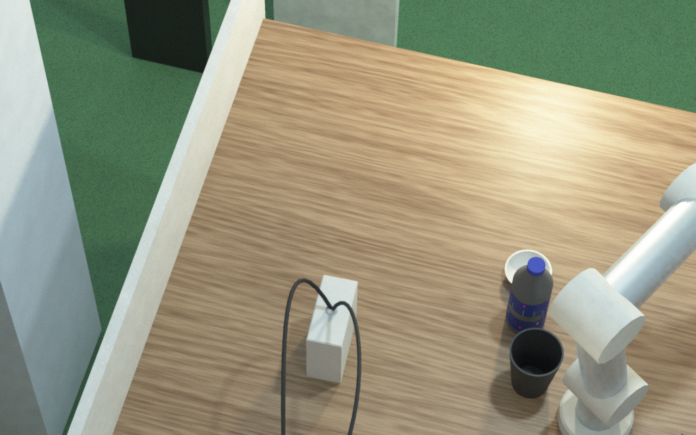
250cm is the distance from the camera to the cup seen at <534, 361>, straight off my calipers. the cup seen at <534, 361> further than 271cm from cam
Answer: No
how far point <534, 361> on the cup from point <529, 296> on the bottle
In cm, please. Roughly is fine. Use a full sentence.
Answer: Taking depth into account, point <534, 361> on the cup and point <529, 296> on the bottle are 11cm apart.
